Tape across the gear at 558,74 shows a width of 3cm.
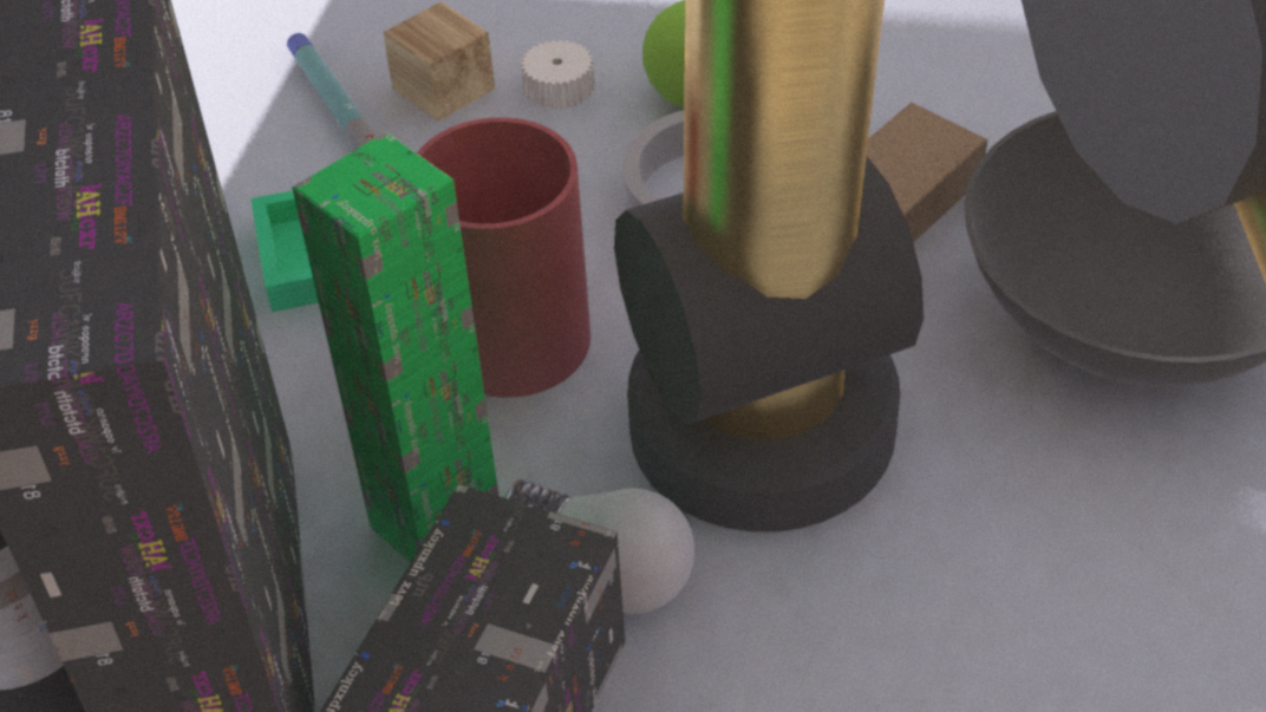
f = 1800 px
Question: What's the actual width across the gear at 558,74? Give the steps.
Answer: True size: about 3.0 cm (from the question)
So the width is 3.0 cm.
